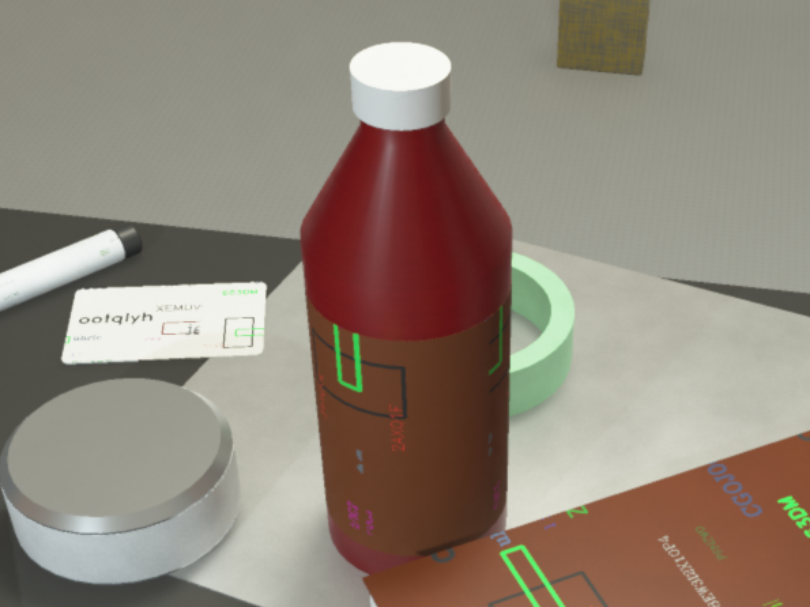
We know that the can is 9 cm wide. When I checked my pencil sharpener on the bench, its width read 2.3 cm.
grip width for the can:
9 cm.
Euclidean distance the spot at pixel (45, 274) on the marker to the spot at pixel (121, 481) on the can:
19.5 cm.
